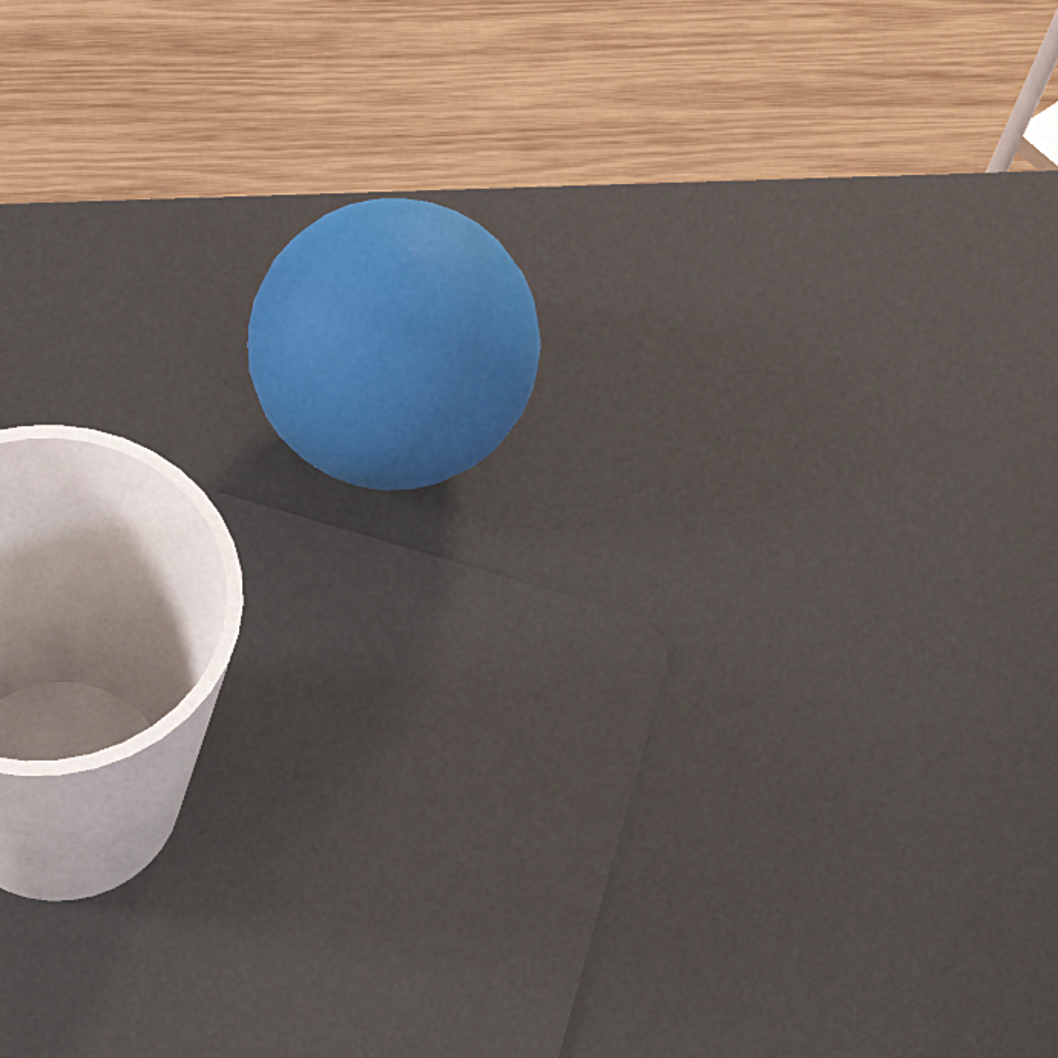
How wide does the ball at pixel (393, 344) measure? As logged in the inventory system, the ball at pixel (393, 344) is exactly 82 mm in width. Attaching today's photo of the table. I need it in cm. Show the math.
Real span = 8.2 cm (your figure)
So the width is 8.2 cm.
